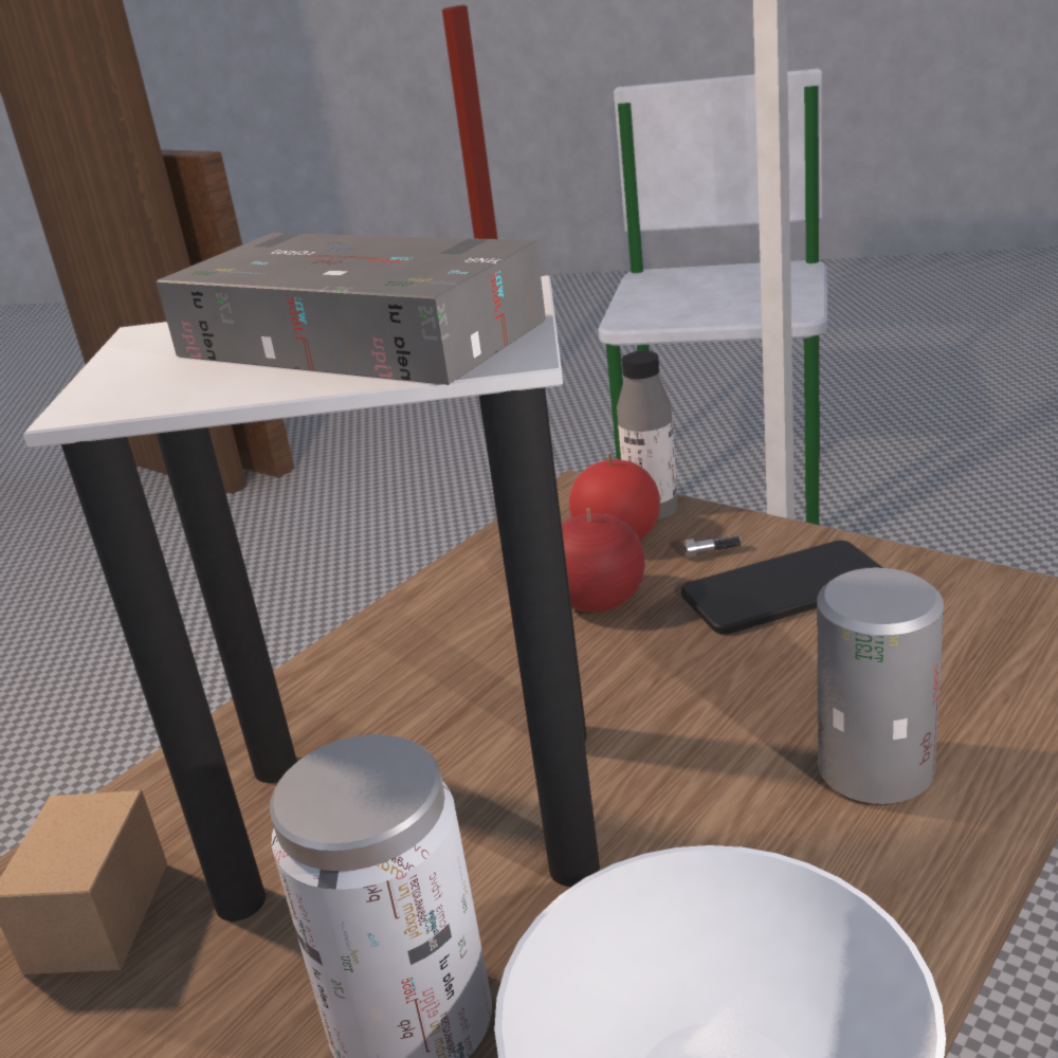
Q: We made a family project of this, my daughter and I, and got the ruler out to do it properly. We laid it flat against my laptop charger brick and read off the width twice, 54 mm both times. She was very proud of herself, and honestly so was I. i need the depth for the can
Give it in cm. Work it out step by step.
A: Physical size ≈ 6.3 cm
Endpoints: (818, 686), (938, 686)
Size in pixels = 938 - 818 = 120 px
Focal length ≈ 1180 px
Depth = focal length × physical size / size in pixels = 1180 × 6.3 / 120 = 62.0 cm
